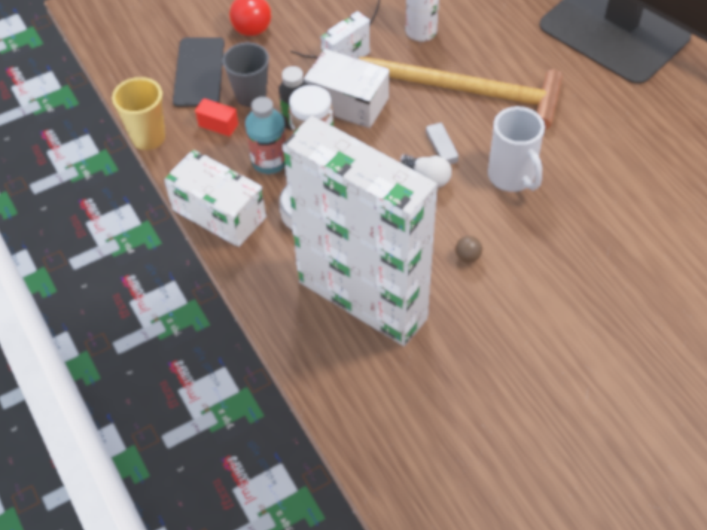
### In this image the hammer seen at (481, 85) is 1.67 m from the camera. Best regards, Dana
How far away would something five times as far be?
Going by the figure you gave, it's 8.35 m.

